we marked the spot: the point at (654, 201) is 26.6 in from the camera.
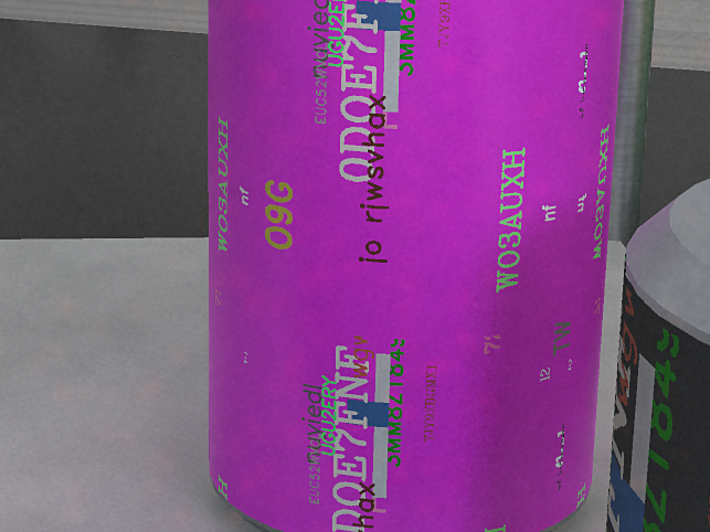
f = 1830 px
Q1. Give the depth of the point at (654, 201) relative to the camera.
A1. 26.6 in

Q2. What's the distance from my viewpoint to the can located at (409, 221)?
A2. 13.6 in

